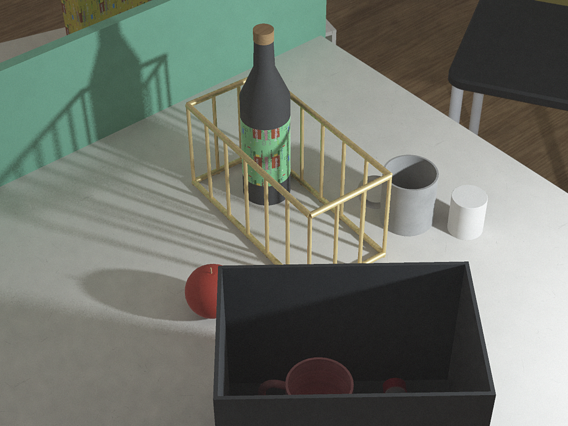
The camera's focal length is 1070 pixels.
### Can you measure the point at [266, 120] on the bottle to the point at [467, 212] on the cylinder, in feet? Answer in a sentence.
The point at [266, 120] on the bottle and the point at [467, 212] on the cylinder are 1.1 feet apart.

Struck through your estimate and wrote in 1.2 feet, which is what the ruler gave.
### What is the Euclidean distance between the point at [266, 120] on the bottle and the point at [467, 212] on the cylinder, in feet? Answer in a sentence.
Taking depth into account, the point at [266, 120] on the bottle and the point at [467, 212] on the cylinder are 1.2 feet apart.

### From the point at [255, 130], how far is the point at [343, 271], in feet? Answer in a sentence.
The segment joining the point at [255, 130] and the point at [343, 271] has a length of 1.4 feet.

